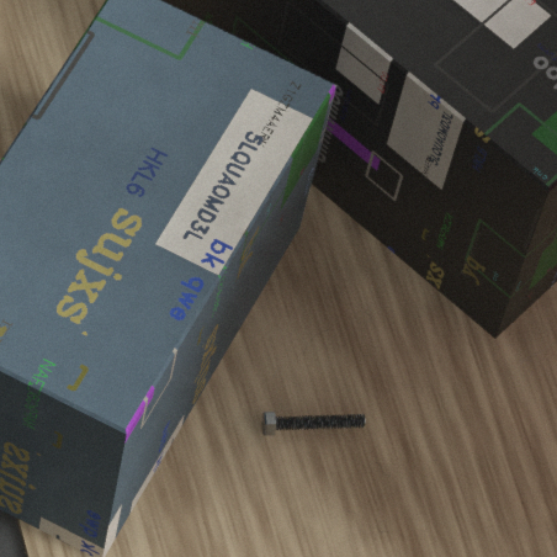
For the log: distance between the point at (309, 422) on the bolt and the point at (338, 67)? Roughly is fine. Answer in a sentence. I'd say 4 in.
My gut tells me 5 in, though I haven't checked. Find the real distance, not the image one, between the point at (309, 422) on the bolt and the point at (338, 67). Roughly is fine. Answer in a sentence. It's about 4 in.
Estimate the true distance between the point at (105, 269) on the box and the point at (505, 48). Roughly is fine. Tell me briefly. ~5 in
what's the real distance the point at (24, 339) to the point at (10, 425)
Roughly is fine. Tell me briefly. ~1 in
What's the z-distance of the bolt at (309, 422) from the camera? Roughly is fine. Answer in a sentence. The bolt at (309, 422) sits about 37 in away.
